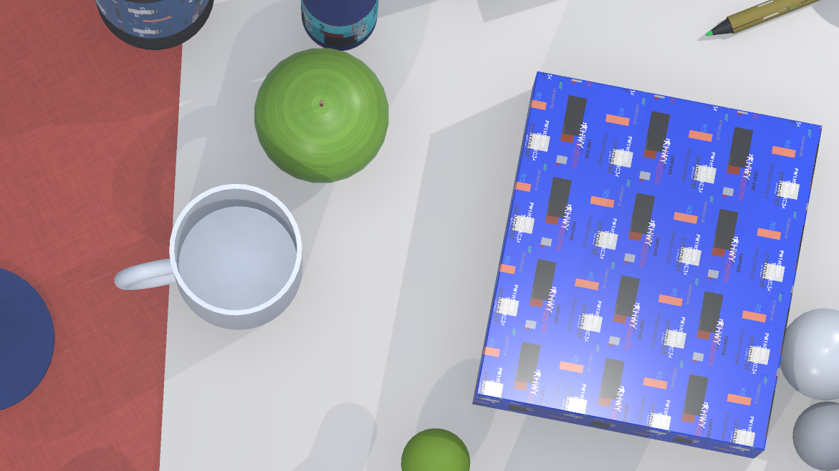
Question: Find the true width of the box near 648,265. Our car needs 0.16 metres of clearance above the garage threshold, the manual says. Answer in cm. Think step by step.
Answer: Distance: about 241.8 cm
Endpoints: (503, 238), (792, 292)
Size in pixels = sqrt((792 - 503)^2 + (292 - 238)^2) = 294 px
Focal length: about 3950 px
Real size = distance * size in pixels / focal length = 241.8 * 294 / 3950 = 18.0 cm
